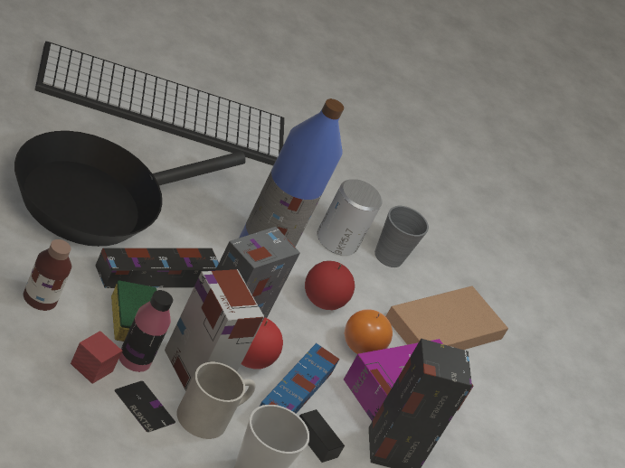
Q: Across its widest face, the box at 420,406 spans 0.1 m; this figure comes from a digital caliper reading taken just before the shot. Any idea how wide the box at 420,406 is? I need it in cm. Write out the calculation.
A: Physical span = 10.0 cm (from the question)
No estimate is needed, so the answer is 10.0 cm.
